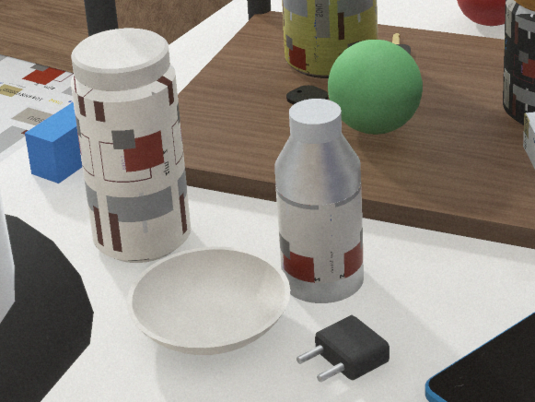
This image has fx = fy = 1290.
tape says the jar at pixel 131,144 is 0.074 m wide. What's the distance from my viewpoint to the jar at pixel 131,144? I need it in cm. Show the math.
True size ≈ 7.4 cm (your figure)
Endpoints: (80, 150), (181, 140)
Size in pixels = √((181 − 80)² + (150 − 140)²) = 101 px
Depth = focal length × true size ÷ size in pixels = 1290 × 7.4 ÷ 101 = 94.5 cm
